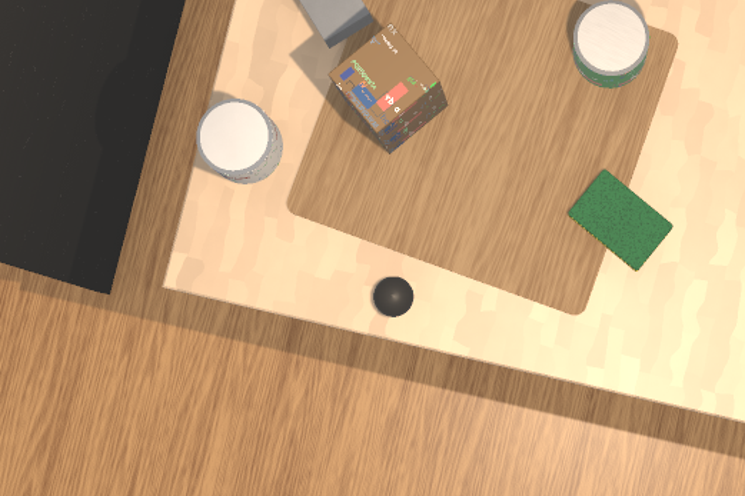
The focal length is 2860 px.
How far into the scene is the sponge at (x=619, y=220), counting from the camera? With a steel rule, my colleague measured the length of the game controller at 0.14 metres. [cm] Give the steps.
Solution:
Real span ≈ 5.8 cm
Edges: (602, 242), (639, 197)
Span in the image = √((639 - 602)² + (242 - 197)²) = 58 px
Distance from the camera = focal length · real span / span in the image = 2860 · 5.8 / 58 = 286.0 cm
